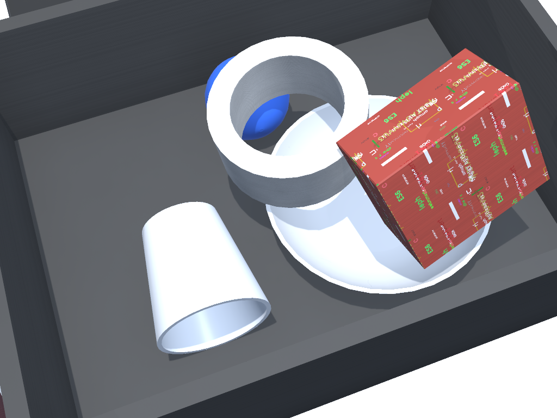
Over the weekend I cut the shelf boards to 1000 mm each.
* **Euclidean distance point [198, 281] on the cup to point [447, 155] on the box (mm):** 169
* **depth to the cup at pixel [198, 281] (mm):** 444
